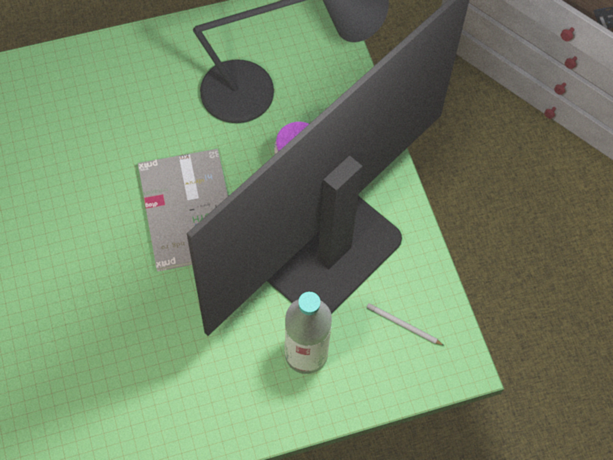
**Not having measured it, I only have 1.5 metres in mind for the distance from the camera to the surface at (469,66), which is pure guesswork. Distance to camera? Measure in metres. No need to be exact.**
2.8 metres.

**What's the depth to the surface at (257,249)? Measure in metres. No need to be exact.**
1.5 metres.

